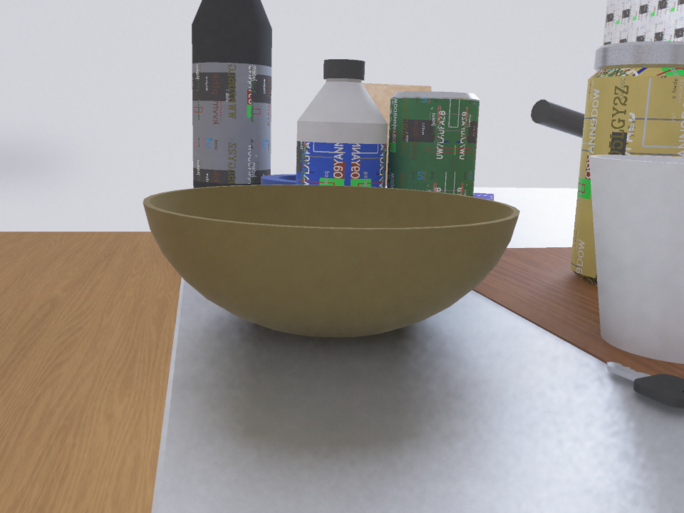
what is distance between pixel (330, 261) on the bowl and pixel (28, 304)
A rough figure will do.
around 288 centimeters

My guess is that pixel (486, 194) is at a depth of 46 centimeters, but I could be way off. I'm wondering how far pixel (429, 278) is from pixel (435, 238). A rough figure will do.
around 2 centimeters

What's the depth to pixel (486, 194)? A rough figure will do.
around 76 centimeters

